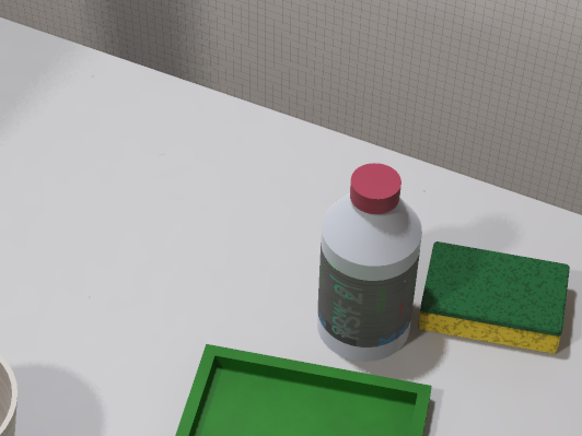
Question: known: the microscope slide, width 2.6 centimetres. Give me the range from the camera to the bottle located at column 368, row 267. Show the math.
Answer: Actual size ≈ 5.9 cm
Opposite edges: (320, 259), (416, 265)
Apparent size = √((416 − 320)² + (265 − 259)²) = 96 px
Focal length ≈ 1380 px
Distance = focal length × actual size / apparent size = 1380 × 5.9 / 96 = 84.8 cm
